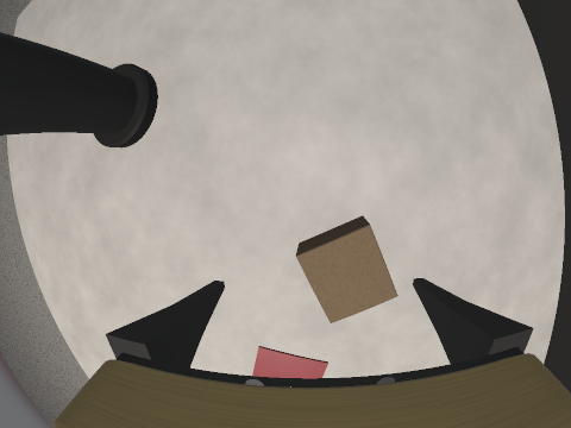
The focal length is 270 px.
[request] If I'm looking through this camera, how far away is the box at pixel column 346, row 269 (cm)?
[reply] It's about 20.7cm away.
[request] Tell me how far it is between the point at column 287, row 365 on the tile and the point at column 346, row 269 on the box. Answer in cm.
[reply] Straight line: 15.4cm.
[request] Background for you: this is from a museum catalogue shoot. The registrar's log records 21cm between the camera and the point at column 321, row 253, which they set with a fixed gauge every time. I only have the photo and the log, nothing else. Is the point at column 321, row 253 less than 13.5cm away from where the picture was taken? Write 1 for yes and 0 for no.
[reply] 0
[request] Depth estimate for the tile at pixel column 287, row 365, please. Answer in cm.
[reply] That's 27.7cm.
